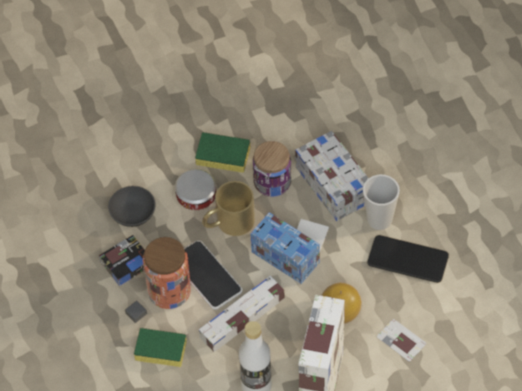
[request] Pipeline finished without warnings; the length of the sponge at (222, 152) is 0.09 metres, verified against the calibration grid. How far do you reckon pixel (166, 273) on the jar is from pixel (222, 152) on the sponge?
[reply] 0.32 metres
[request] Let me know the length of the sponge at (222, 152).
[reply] 0.09 metres
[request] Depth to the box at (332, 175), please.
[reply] 3.28 metres
